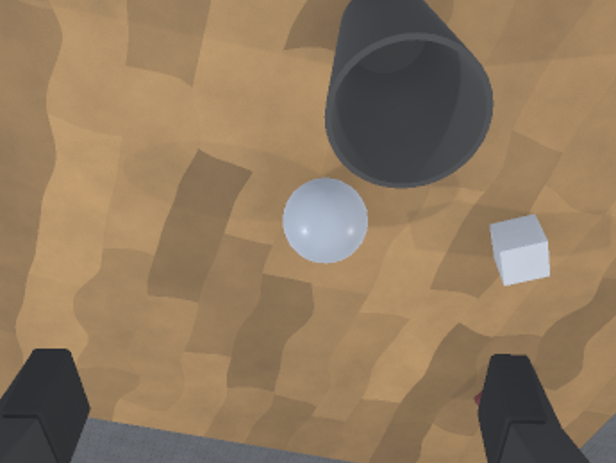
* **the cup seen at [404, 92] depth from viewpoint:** 37 centimetres.
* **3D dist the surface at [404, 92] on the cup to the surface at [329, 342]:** 24 centimetres.
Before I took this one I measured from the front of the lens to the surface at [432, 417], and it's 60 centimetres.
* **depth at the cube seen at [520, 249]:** 43 centimetres.
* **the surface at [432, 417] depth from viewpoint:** 60 centimetres.
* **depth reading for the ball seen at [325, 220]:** 40 centimetres.
